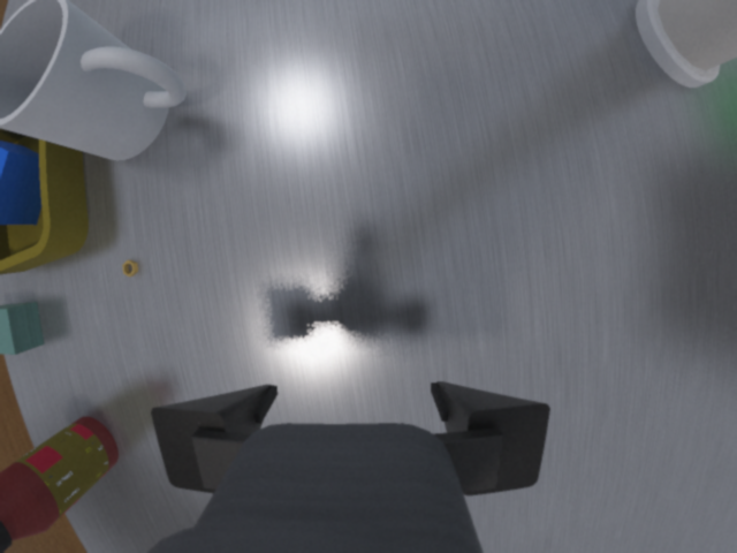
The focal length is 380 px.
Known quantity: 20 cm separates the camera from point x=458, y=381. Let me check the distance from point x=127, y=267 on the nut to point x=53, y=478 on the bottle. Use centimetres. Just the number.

13.3

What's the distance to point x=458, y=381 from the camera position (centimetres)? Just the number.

20

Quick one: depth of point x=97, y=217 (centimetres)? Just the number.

18.9

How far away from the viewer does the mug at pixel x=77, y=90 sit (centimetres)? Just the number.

11

